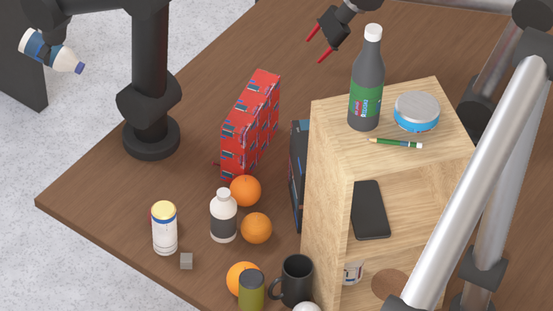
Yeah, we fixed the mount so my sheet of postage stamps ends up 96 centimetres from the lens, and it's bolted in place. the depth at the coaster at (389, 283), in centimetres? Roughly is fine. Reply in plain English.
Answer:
Maybe 277 centimetres.
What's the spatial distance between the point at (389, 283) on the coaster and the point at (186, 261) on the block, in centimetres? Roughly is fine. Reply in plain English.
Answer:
It's about 44 centimetres.
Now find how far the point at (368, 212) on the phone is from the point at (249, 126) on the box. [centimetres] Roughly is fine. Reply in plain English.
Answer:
Roughly 41 centimetres.
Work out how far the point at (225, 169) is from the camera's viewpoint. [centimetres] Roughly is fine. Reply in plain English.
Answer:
About 294 centimetres from the camera.
